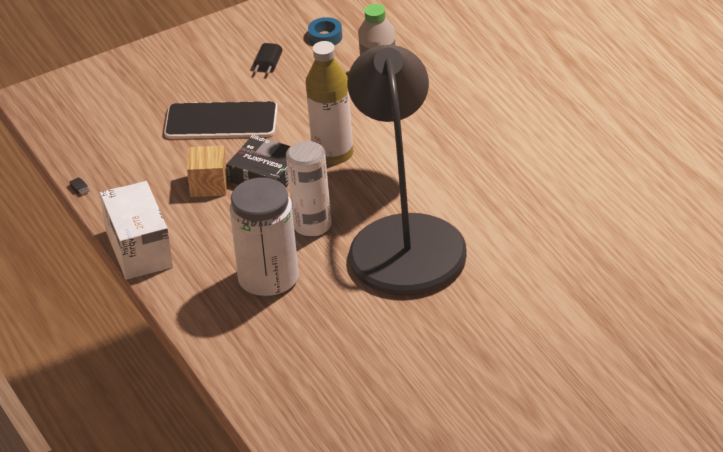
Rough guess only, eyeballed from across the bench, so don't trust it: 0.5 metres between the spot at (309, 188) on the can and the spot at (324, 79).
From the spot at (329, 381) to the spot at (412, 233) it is 0.3 metres.
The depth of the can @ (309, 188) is 3.8 metres.
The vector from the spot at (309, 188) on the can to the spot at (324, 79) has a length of 0.2 metres.
